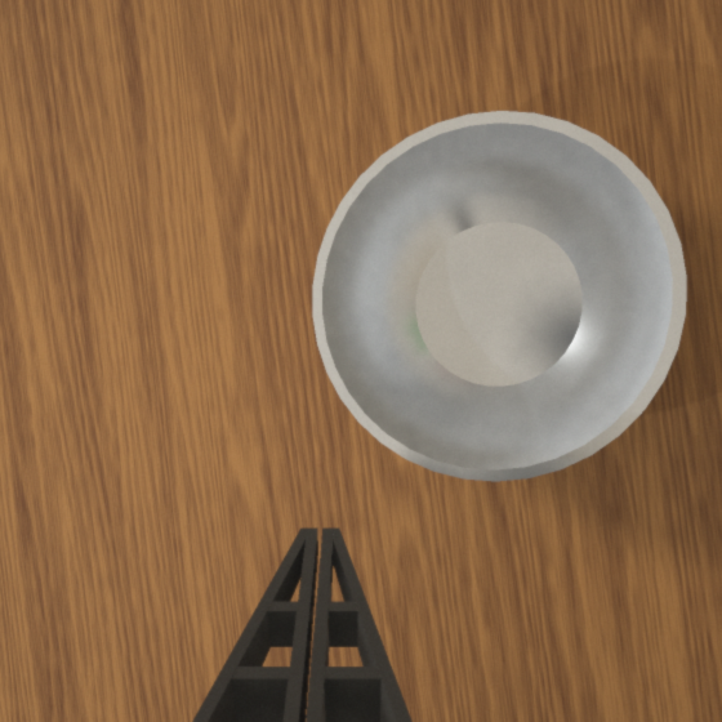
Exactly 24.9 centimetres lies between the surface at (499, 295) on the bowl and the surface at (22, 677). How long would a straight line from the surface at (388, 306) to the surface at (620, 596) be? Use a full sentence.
As the crow flies, the surface at (388, 306) to the surface at (620, 596) is 11.2 centimetres.
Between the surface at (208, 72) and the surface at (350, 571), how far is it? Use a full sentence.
In the real scene, the surface at (350, 571) and the surface at (208, 72) are separated by 18.5 centimetres, point to point.
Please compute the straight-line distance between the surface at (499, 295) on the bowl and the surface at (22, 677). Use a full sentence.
From the surface at (499, 295) on the bowl to the surface at (22, 677) it is 24.9 centimetres.
